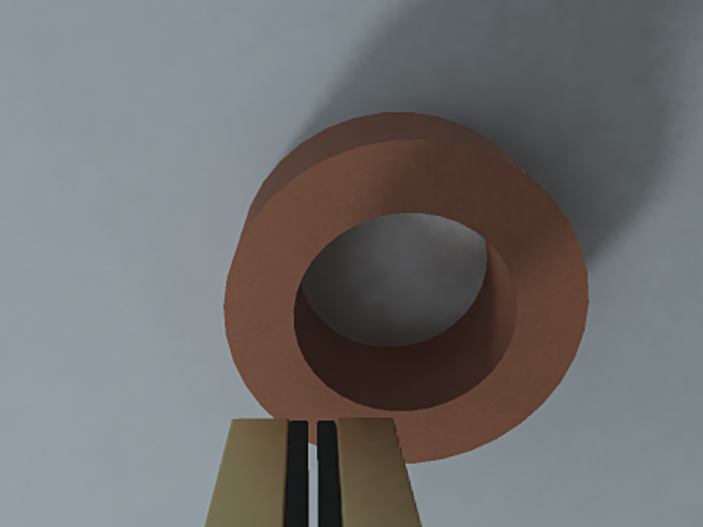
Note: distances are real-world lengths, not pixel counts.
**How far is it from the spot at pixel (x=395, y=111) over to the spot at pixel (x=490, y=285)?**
Estimated: 3cm.

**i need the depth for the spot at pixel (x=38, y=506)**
Approximately 13cm.

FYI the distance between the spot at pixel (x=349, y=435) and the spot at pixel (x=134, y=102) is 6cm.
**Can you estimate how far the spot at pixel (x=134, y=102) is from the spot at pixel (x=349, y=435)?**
6cm

